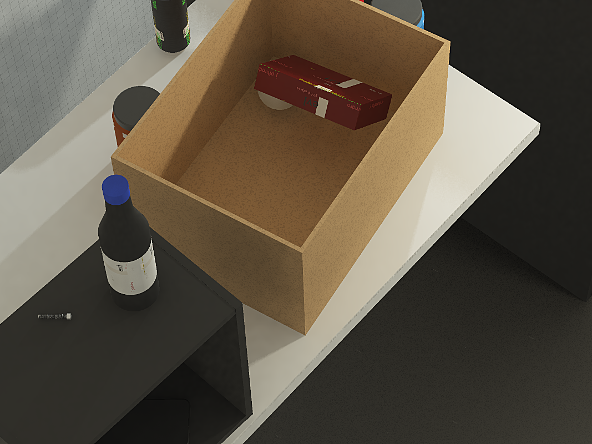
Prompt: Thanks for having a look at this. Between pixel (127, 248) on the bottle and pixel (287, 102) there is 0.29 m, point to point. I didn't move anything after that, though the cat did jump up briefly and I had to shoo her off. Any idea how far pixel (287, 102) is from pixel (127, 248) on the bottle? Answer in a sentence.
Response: It comes to 0.29 m.

